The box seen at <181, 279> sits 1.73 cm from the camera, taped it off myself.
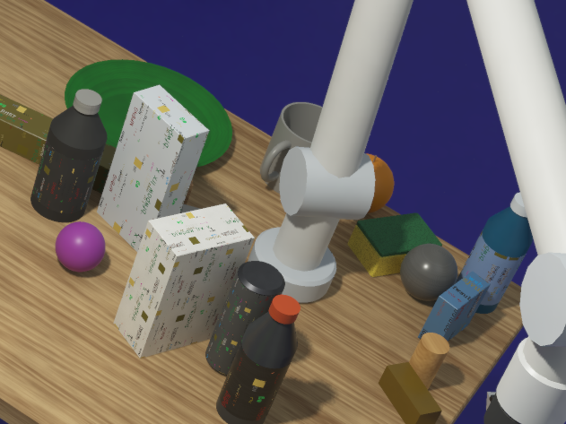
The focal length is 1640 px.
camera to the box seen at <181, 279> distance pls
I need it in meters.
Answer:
That 1.73 cm doesn't fit this picture. I'd estimate 1.73m.
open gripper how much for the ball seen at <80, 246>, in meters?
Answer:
0.05m
